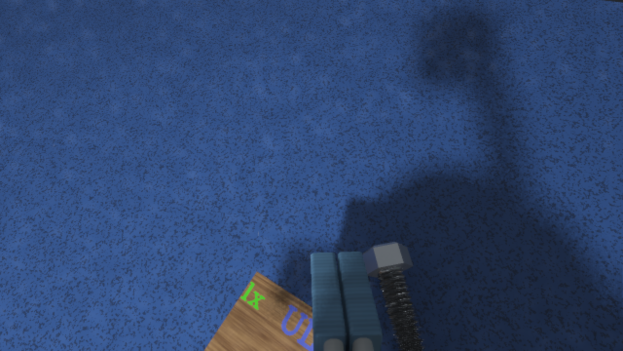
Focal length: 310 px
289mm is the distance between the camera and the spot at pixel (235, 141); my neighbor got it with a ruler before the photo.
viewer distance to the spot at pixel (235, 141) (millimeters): 289
